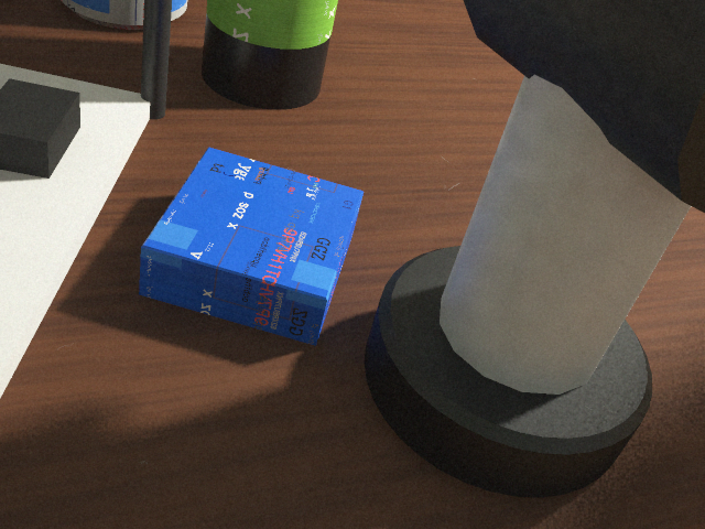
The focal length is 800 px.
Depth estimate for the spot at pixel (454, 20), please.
Somewhere near 648 millimeters.

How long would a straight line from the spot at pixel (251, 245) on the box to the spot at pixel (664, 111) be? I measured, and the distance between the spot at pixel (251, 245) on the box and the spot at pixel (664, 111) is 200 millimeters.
I get 200 millimeters.

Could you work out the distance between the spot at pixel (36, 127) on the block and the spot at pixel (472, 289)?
230 millimeters

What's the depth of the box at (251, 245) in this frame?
360 millimeters from the camera.

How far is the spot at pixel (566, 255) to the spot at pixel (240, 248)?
Straight line: 149 millimeters.

